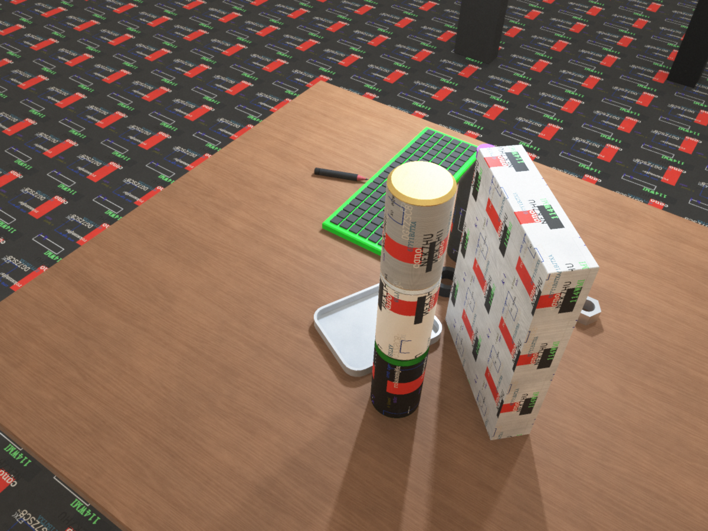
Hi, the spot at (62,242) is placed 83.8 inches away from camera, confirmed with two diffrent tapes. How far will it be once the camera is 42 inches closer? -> Going by the figure you gave, it's 41.8 inches.
